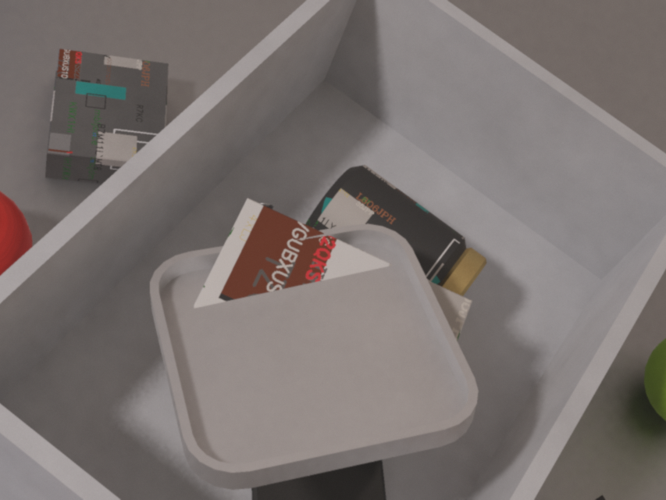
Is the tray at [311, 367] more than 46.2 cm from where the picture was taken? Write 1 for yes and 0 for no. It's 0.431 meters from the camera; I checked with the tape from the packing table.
0.
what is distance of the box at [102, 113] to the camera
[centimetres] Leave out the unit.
55.5
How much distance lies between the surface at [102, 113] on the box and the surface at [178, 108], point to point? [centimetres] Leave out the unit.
5.7
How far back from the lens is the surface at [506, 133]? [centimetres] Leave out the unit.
58.3
